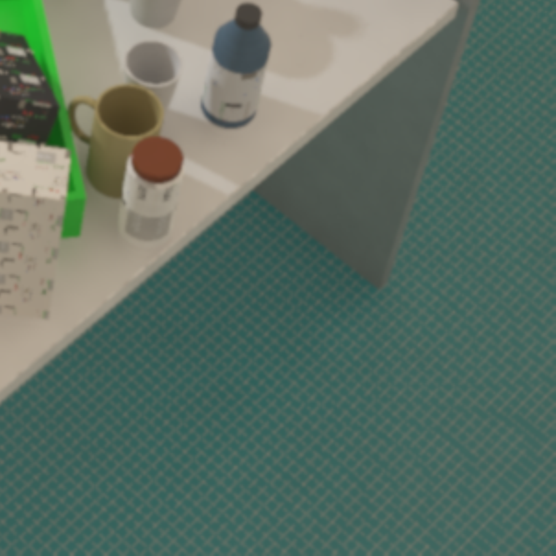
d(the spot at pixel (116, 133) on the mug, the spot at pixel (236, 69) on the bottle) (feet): 0.5
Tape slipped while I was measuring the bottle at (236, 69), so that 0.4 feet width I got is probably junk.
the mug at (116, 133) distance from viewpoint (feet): 9.8
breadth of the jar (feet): 0.2
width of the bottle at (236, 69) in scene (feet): 0.2
